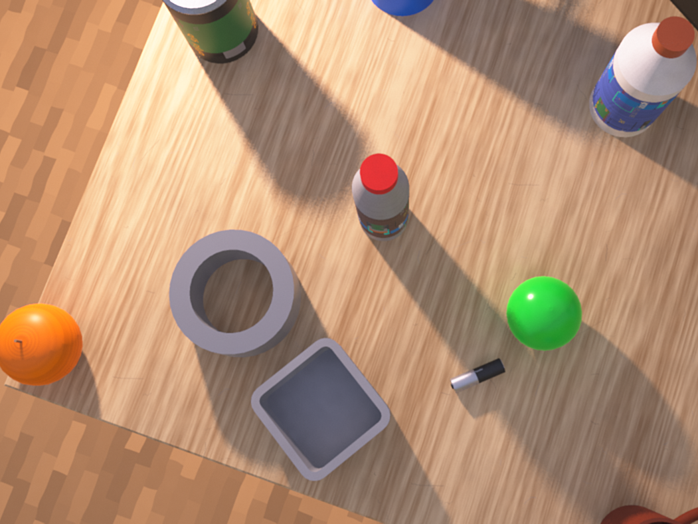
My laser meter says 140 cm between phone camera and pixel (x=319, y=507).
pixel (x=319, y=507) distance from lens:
140 cm
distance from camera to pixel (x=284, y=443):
69.2 cm
